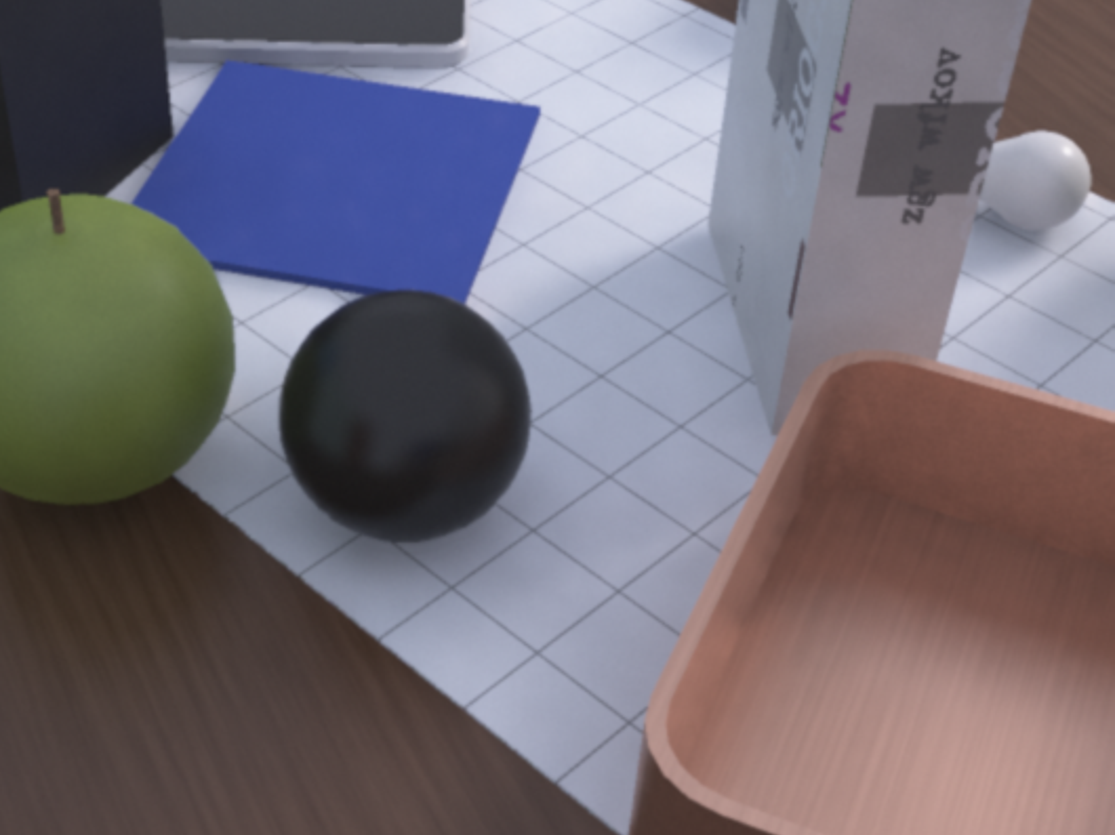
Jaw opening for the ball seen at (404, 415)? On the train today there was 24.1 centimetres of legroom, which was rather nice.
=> 5.5 centimetres, roughly.
